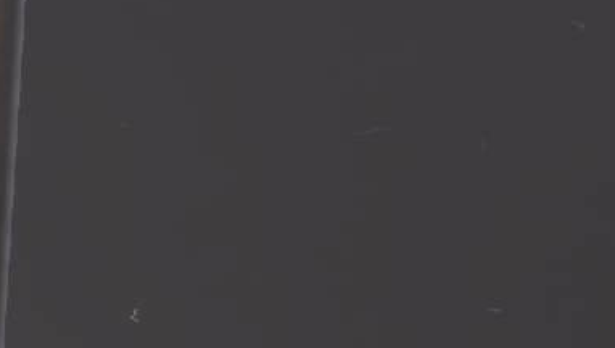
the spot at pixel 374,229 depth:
28 in
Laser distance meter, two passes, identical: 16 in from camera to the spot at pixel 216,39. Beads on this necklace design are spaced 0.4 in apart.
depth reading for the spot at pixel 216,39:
16 in
